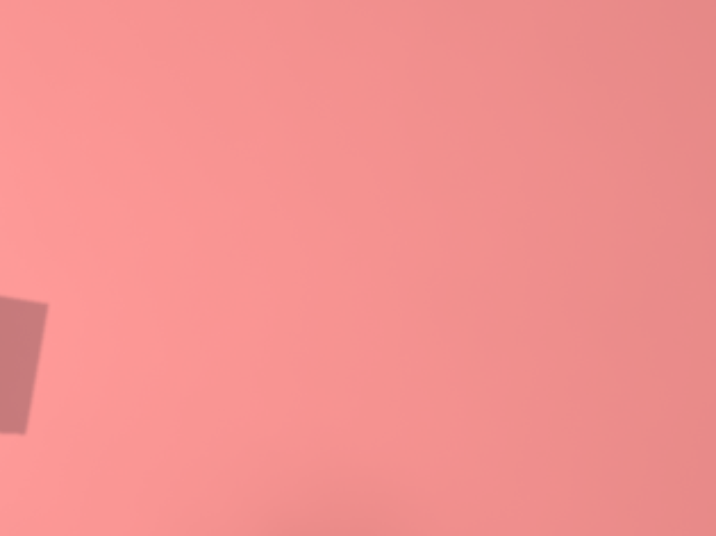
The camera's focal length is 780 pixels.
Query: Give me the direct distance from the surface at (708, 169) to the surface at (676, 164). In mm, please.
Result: ~8 mm
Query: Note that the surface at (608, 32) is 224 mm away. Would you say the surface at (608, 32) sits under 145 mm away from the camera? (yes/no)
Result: no
